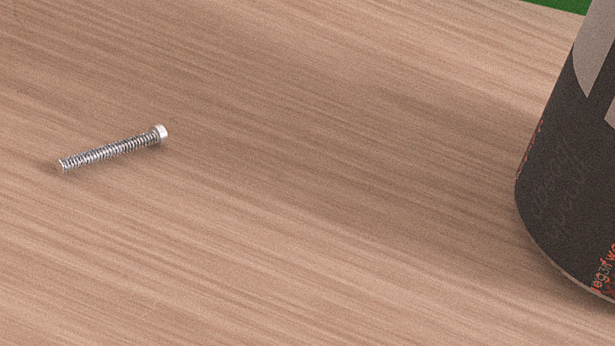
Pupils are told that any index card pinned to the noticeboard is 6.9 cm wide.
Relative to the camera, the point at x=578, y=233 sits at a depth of 37.1 cm.
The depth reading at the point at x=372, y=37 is 42.5 cm.
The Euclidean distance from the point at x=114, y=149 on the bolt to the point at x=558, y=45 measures 12.1 cm.
